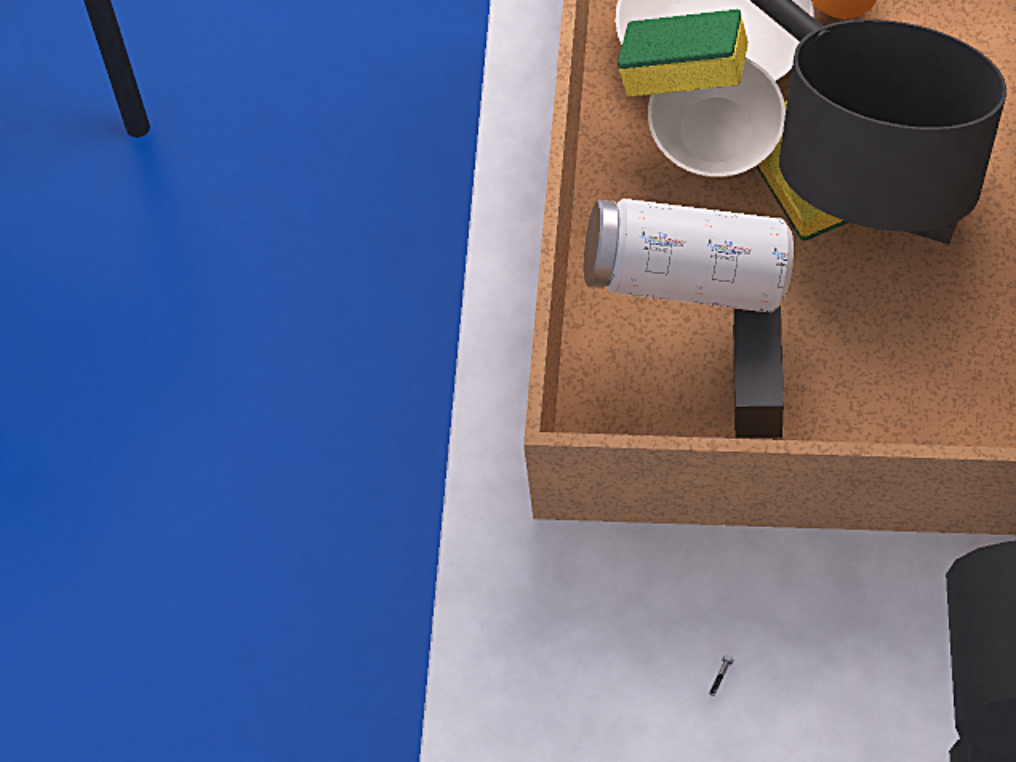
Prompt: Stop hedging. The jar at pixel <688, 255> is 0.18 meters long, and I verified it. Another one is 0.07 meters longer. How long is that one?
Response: That comes to 0.25 meters.

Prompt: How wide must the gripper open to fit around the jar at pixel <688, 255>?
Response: 0.08 meters

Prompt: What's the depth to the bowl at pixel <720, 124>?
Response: 2.47 meters from the camera.

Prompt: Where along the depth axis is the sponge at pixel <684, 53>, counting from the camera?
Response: The depth is 2.38 meters.

